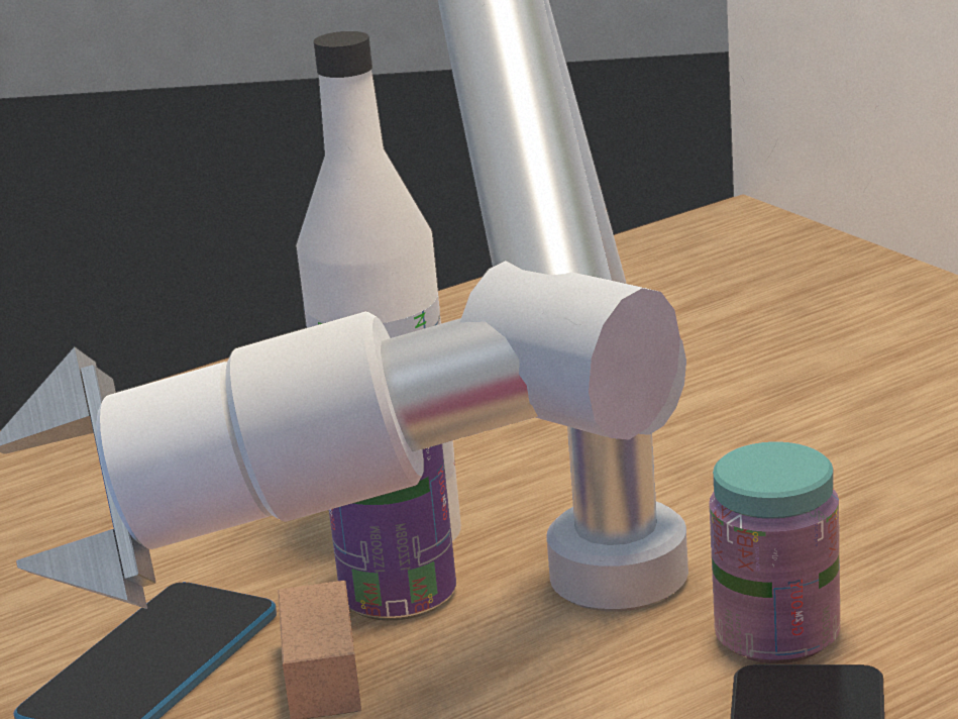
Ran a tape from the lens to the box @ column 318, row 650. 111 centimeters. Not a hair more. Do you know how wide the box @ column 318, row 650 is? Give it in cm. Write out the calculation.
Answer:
Depth: about 111.0 cm, as given
Edge pixels: (282, 655), (352, 646)
Apparent size = sqrt((352 - 282)^2 + (655 - 646)^2) = 71 px
Focal length: about 2220 px
Real size = depth * apparent size / focal length = 111.0 * 71 / 2220 = 3.5 cm
